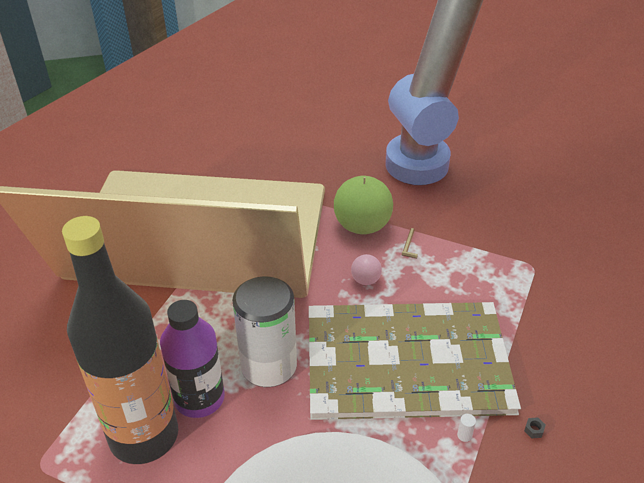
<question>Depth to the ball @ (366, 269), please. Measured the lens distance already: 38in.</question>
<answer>38in</answer>
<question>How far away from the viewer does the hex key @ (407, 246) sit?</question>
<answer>~41in</answer>
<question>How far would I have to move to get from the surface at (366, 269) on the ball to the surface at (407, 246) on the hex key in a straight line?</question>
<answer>~4in</answer>
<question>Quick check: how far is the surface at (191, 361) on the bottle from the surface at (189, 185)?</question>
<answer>~16.6in</answer>
